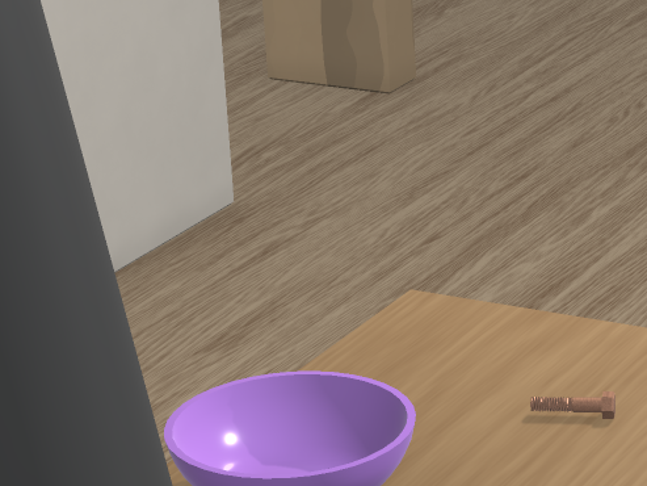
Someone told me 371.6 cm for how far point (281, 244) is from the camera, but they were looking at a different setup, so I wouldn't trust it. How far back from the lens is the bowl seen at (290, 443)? ~97.4 cm
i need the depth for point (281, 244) ~304.3 cm
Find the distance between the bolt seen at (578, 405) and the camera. ~99.3 cm
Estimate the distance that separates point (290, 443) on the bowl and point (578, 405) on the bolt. ~11.3 cm
